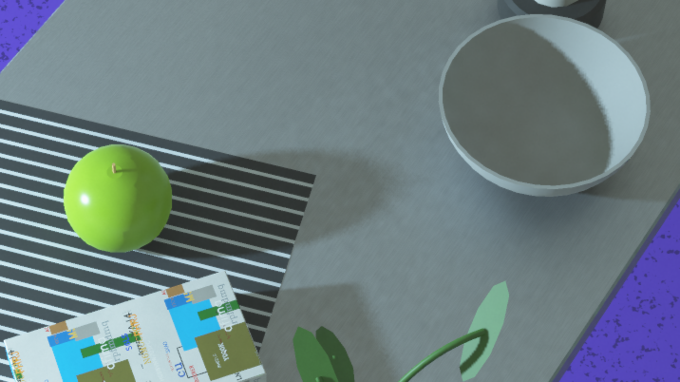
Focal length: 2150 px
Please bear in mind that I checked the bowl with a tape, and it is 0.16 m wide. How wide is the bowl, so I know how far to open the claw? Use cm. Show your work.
Real size ~ 16.0 cm, as given
Answer: 16.0 cm
